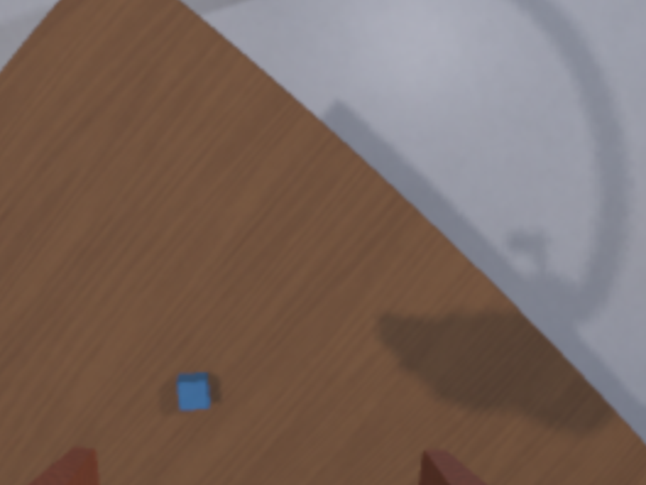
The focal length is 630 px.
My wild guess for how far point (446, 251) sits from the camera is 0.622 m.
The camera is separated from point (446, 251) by 0.416 m.
